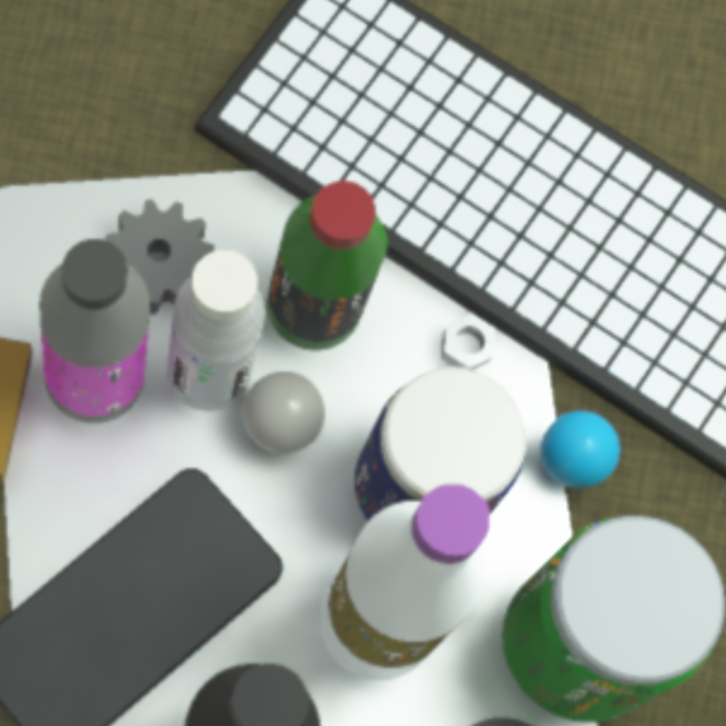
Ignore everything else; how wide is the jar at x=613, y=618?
0.081 metres.
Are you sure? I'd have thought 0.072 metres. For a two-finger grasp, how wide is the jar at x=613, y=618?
0.081 metres.
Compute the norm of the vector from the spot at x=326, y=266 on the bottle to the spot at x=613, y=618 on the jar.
0.213 metres.
